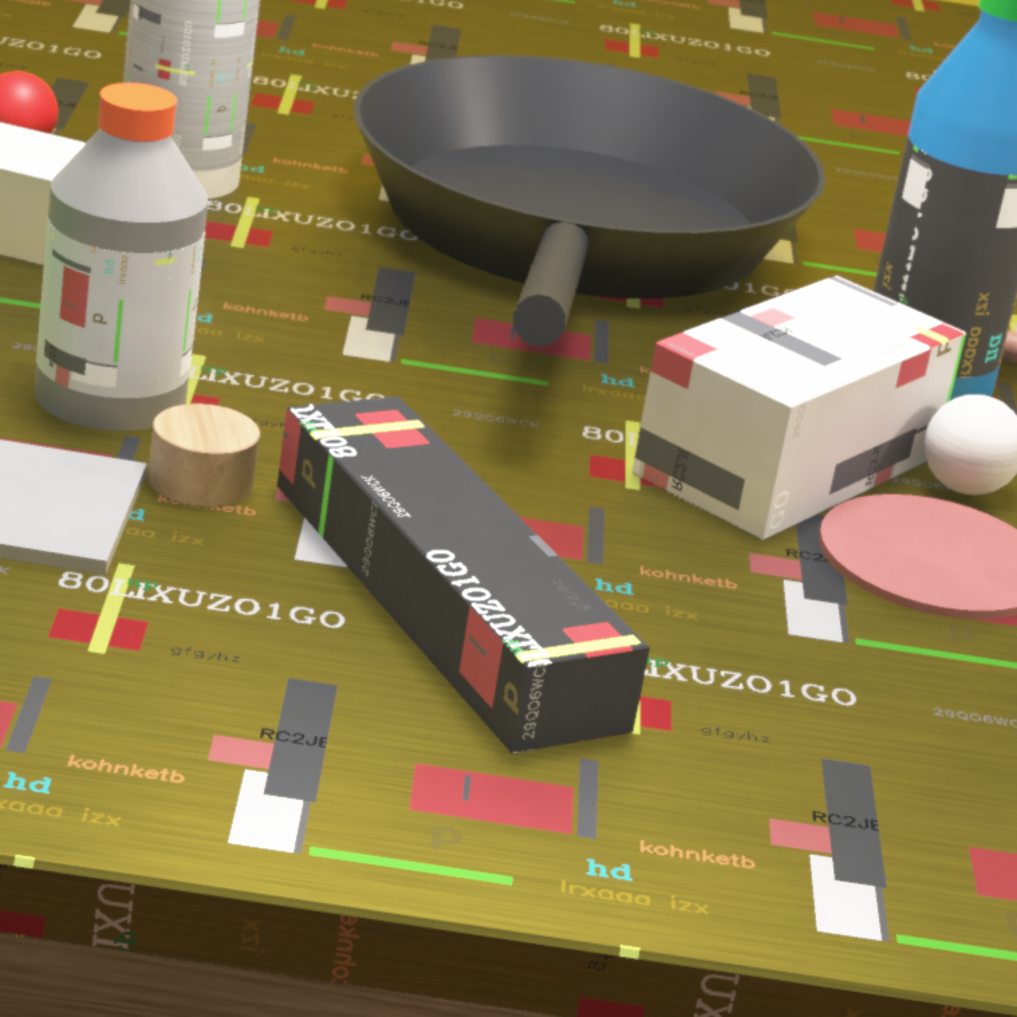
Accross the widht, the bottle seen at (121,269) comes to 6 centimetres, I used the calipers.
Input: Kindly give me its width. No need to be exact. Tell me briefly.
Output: 6 centimetres wide.
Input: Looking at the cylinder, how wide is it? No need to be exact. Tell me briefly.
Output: 4 centimetres
